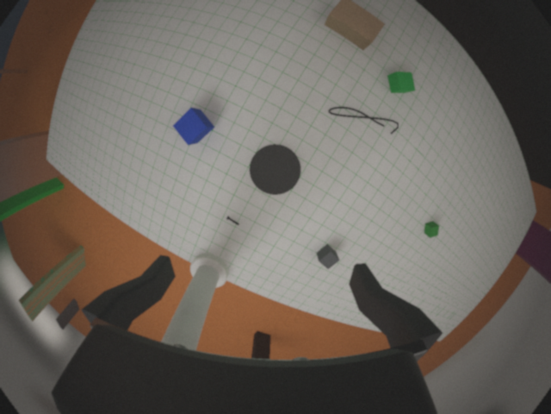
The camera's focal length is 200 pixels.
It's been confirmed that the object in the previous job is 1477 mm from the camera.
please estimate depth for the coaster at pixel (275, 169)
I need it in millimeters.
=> 361 mm.
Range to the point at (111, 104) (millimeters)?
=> 311 mm.
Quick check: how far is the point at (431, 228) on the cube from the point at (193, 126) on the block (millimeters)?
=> 531 mm.
